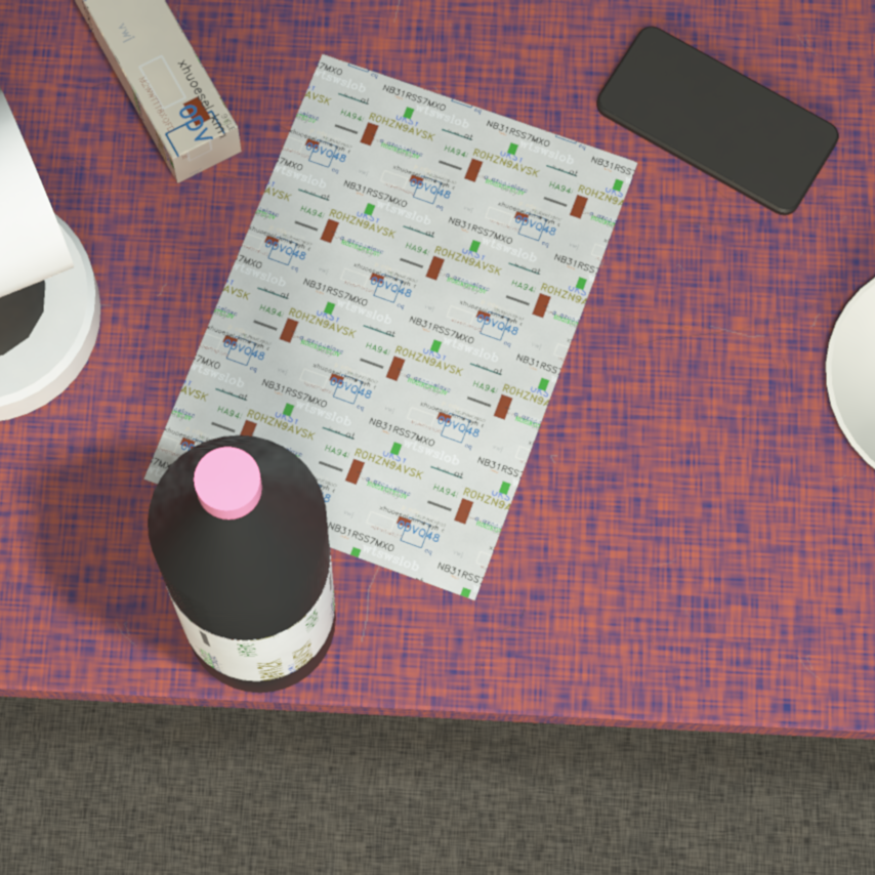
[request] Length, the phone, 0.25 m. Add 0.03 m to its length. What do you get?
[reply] Going by the figure you gave, it's 0.28 m.
